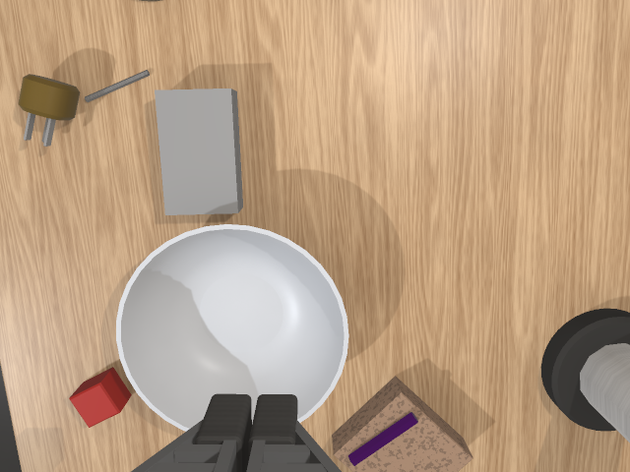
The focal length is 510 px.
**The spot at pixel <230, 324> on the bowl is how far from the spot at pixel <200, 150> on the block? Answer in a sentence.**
Measured point to point, the spot at pixel <200, 150> on the block and the spot at pixel <230, 324> on the bowl are 0.128 m apart.

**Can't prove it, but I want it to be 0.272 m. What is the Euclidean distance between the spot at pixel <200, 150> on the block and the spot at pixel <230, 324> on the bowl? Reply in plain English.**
Straight-line distance, the spot at pixel <200, 150> on the block to the spot at pixel <230, 324> on the bowl: 0.128 m.

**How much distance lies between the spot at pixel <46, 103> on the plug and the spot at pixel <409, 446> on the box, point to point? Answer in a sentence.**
Measured point to point, the spot at pixel <46, 103> on the plug and the spot at pixel <409, 446> on the box are 0.332 m apart.

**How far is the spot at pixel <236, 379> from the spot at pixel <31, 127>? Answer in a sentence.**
The Euclidean distance from the spot at pixel <236, 379> to the spot at pixel <31, 127> measures 0.217 m.

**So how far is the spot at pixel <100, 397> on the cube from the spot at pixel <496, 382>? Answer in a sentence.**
From the spot at pixel <100, 397> on the cube to the spot at pixel <496, 382> it is 0.289 m.

